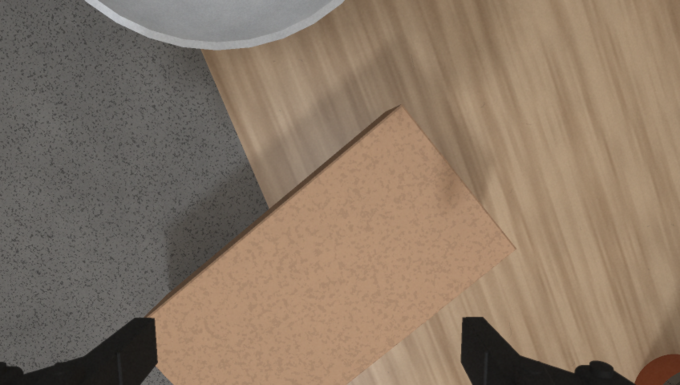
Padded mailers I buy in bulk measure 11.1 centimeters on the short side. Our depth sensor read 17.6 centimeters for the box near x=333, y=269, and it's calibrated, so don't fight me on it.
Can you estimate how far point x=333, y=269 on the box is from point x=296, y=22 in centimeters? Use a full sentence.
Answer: The direct distance between point x=333, y=269 on the box and point x=296, y=22 works out to 10.4 centimetres.
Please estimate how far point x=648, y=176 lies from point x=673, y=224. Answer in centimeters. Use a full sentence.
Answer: Going straight from point x=648, y=176 to point x=673, y=224 covers 3 centimetres.
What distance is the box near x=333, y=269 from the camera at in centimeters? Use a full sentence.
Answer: The box near x=333, y=269 sits 17.6 centimetres from the camera.
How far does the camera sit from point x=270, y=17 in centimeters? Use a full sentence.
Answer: The z-distance from the camera to point x=270, y=17 is 19.2 centimetres.
